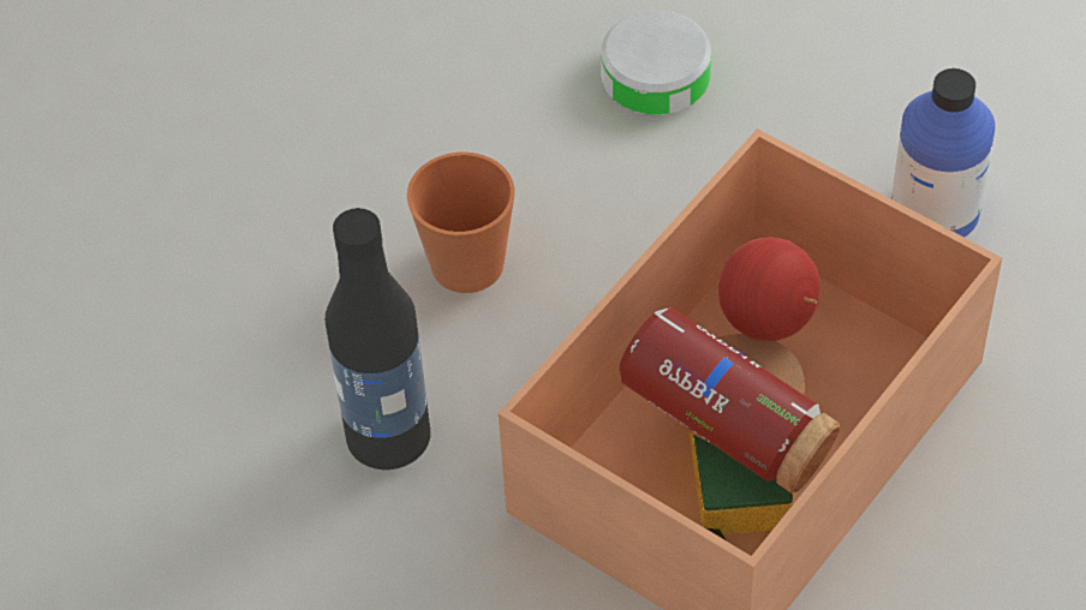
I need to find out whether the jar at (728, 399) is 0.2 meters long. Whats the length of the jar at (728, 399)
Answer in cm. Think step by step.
Depth ≈ 159.8 cm
Edge pixels: (633, 336), (821, 462)
Size in pixels = √((821 − 633)² + (462 − 336)²) = 226 px
Focal length ≈ 2430 px
Physical size = depth × size in pixels / focal length = 159.8 × 226 / 2430 = 14.9 cm
